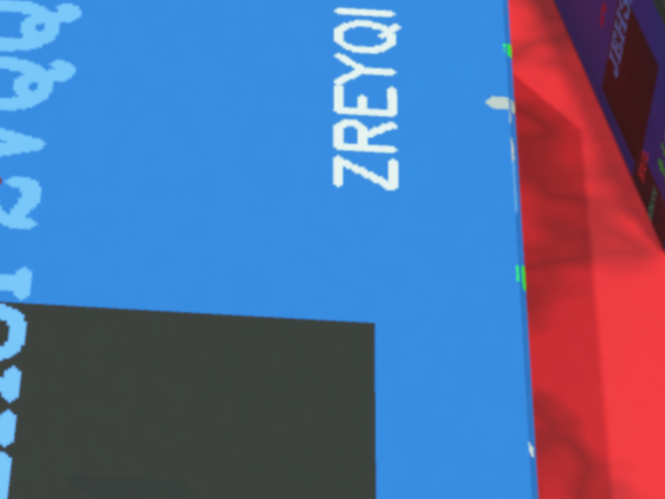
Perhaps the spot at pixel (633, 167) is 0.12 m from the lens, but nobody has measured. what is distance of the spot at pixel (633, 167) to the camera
It's 0.391 m away.

